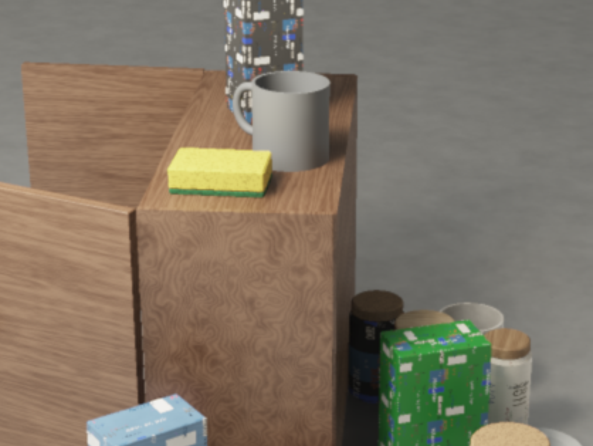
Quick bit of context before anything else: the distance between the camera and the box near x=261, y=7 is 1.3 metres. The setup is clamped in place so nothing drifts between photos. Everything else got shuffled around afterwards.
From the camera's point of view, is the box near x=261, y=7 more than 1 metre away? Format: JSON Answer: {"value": true}
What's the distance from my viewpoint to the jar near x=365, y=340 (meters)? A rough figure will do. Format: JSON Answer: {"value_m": 1.4}
